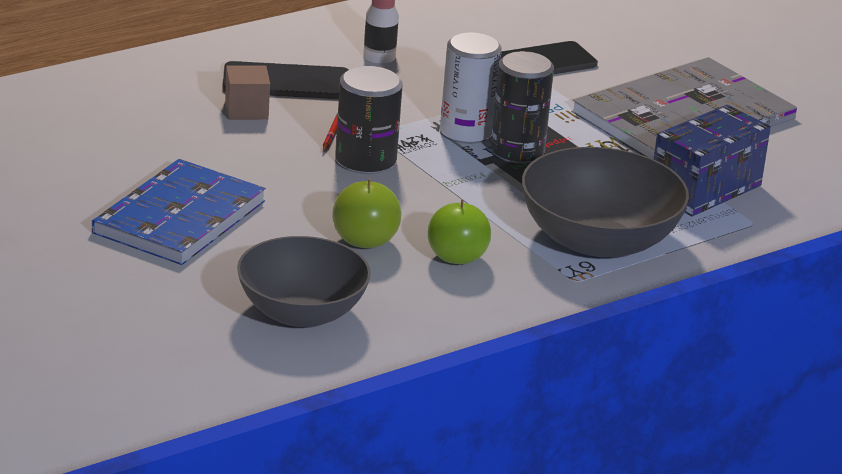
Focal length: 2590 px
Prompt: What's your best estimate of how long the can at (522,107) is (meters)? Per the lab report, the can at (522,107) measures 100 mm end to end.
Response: 0.1m

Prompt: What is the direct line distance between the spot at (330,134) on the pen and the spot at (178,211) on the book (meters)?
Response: 0.21m

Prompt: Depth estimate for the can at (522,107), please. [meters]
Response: 2.29m

